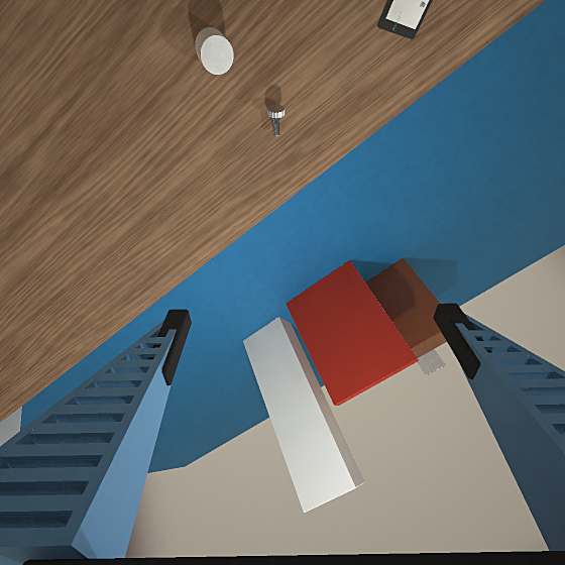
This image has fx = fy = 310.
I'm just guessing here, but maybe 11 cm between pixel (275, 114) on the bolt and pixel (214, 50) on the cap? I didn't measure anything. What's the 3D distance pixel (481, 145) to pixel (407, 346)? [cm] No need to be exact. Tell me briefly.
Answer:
Approximately 125 cm.
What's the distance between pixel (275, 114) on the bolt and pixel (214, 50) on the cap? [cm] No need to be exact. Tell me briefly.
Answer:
~9 cm
